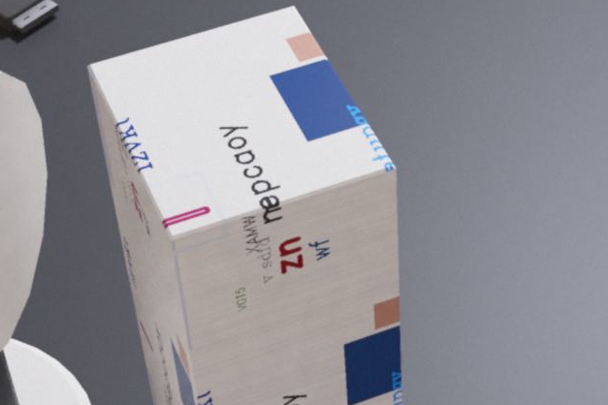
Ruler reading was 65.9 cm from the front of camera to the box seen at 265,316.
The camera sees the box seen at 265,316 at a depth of 65.9 cm.
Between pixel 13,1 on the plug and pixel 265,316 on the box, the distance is 56 cm.
